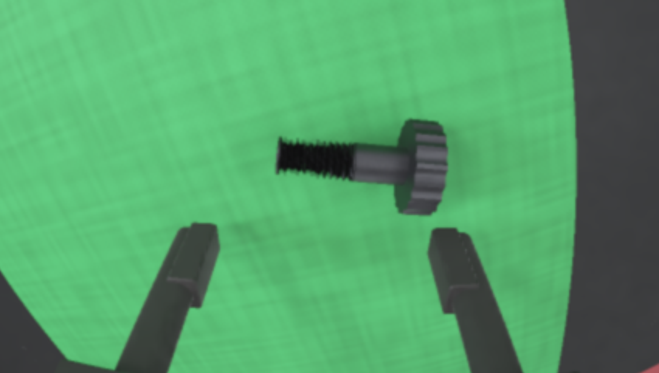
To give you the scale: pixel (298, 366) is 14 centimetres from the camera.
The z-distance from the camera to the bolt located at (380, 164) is 8.8 centimetres.
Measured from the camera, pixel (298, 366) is 14 centimetres away.
